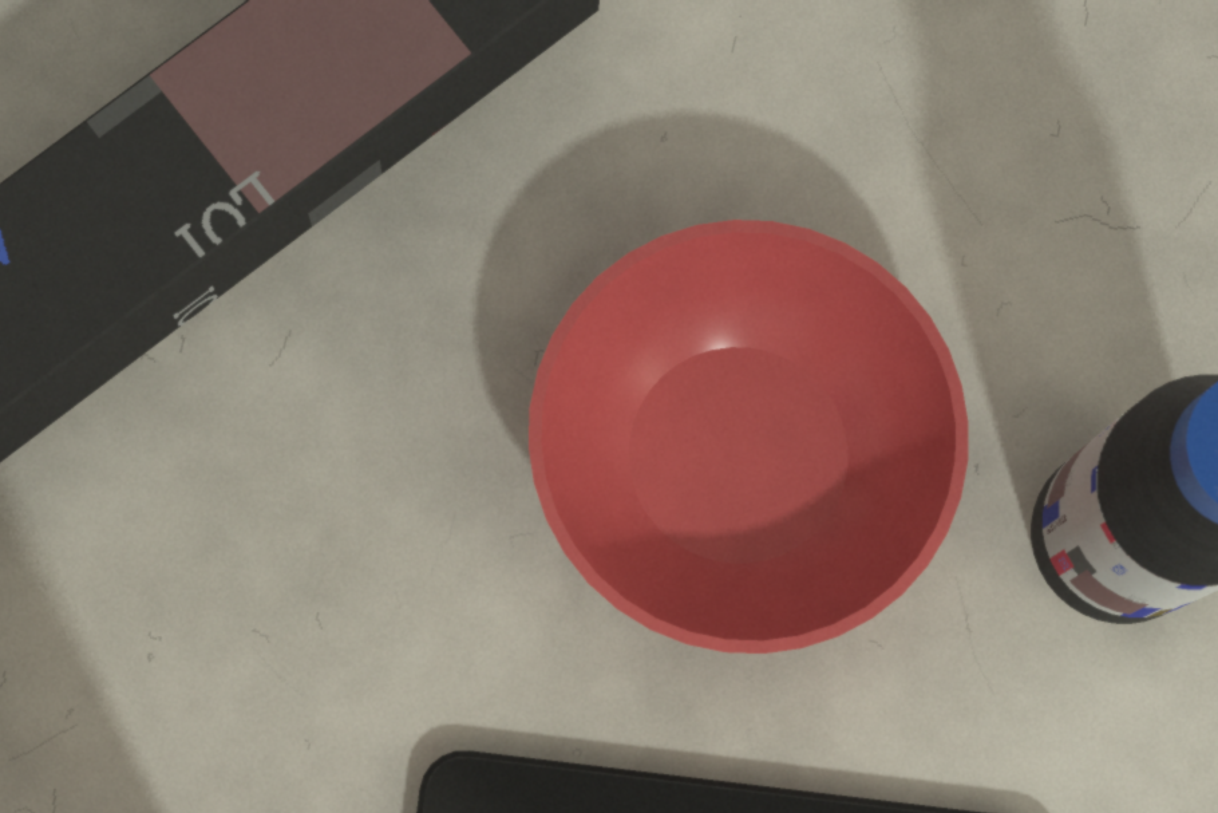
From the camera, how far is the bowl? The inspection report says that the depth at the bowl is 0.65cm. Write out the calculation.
0.65cm can't be right, so I'll go by the picture.
True size ≈ 10.1 cm
Edge pixels: (529, 436), (968, 436)
Size in pixels = 968 - 529 = 439 px
Focal length ≈ 2690 px
Distance from the camera = focal length * true size / size in pixels = 2690 * 10.1 / 439 = 61.9 cm
